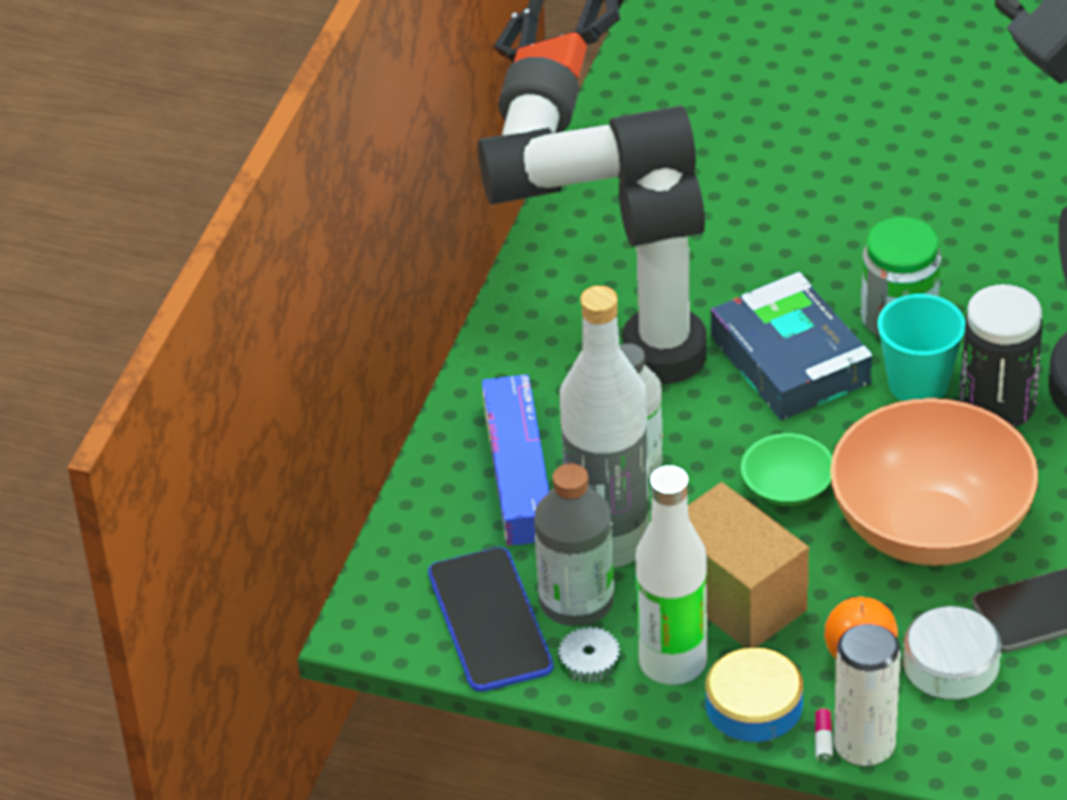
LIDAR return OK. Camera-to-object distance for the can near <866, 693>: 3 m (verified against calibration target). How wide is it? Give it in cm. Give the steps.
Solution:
Distance from the camera = 300.0 cm (as stated)
Edges: (836, 692), (896, 696)
Apparent span = √((896 − 836)² + (696 − 692)²) = 60 px
Focal length ≈ 3480 px
True span = distance from the camera × apparent span ÷ focal length = 300.0 × 60 ÷ 3480 = 5.2 cm
